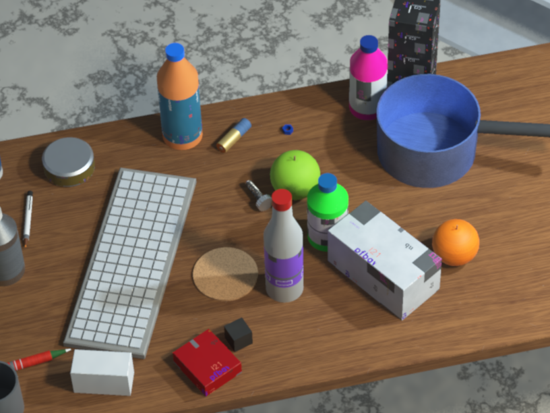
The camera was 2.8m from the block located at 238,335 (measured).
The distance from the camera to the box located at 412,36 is 3m.
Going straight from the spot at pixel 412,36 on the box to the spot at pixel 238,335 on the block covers 0.5m.
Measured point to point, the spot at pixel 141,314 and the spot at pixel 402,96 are 0.5m apart.
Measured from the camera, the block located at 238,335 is 2.8m away.
